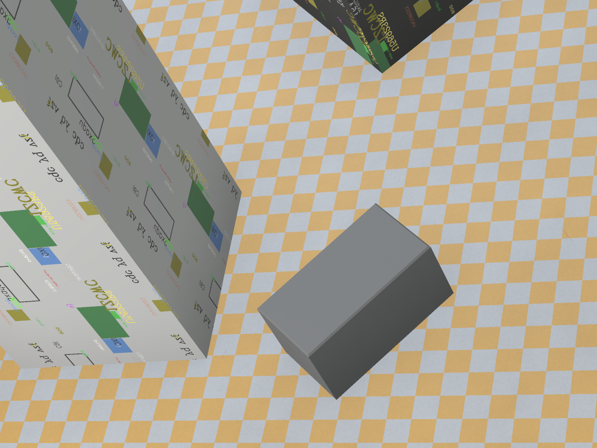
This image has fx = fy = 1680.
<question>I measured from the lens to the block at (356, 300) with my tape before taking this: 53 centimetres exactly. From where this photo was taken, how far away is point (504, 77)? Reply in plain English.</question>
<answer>The depth is 60.1 centimetres.</answer>
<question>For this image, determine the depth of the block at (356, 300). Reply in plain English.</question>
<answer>According to the information above, 53 centimetres.</answer>
